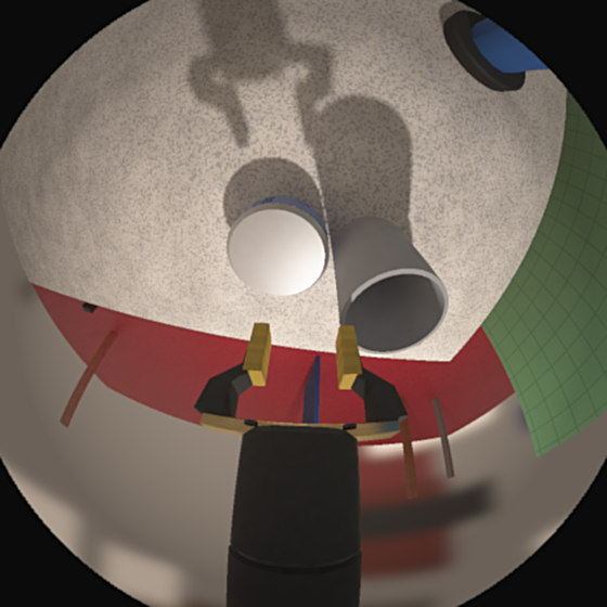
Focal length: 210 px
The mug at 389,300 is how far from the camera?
Roughly 179 millimetres

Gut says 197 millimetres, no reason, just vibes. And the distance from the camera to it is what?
Roughly 179 millimetres

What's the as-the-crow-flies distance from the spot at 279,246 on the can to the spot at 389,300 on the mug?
Roughly 107 millimetres

